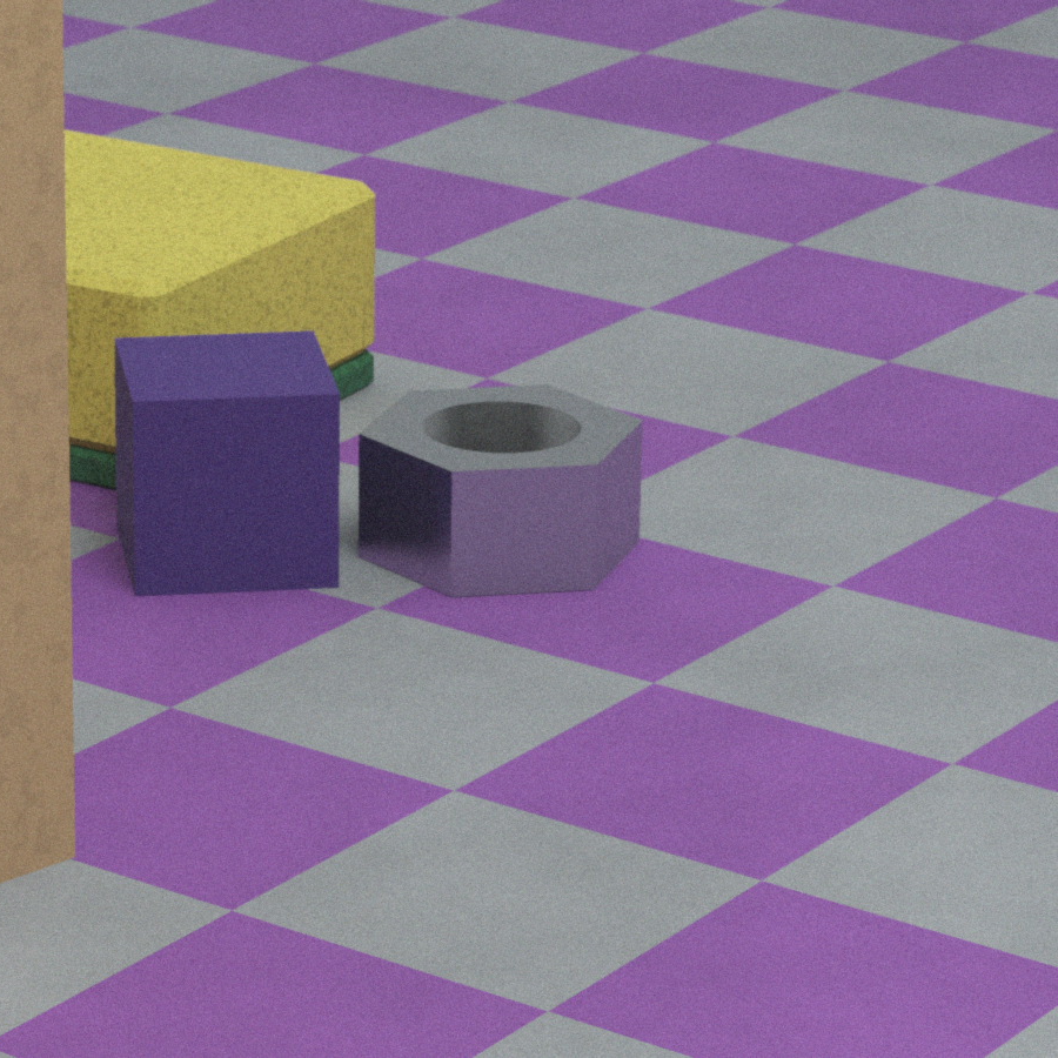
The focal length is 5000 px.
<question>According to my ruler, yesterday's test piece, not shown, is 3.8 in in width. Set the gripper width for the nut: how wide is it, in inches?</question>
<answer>~1.7 in</answer>
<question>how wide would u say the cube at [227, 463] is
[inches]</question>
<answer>~1.4 in</answer>
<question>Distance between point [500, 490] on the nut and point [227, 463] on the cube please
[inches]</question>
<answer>~1.6 in</answer>
